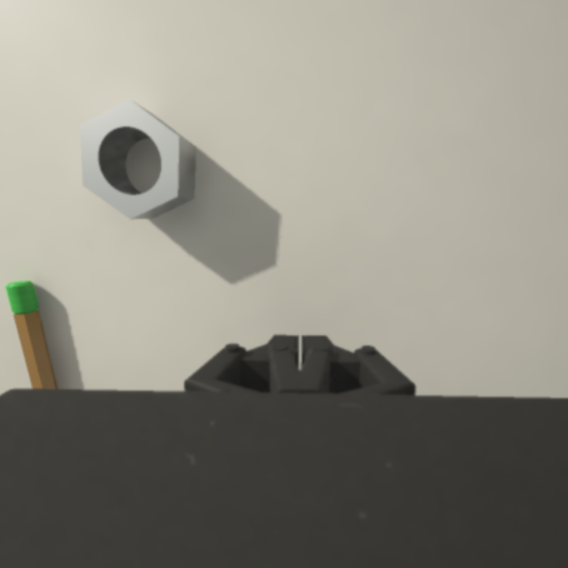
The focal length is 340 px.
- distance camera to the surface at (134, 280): 140 mm.
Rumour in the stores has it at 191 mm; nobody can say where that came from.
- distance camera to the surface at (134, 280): 140 mm.
